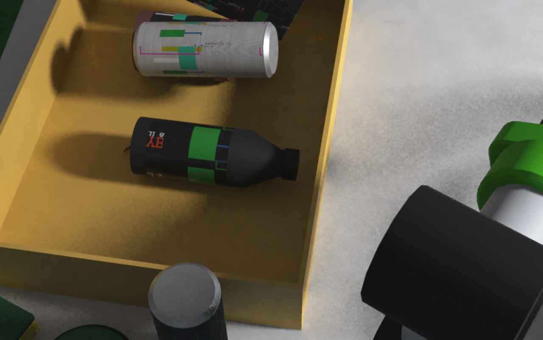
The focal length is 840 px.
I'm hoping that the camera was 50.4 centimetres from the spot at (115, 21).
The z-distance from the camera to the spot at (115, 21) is 96 centimetres.
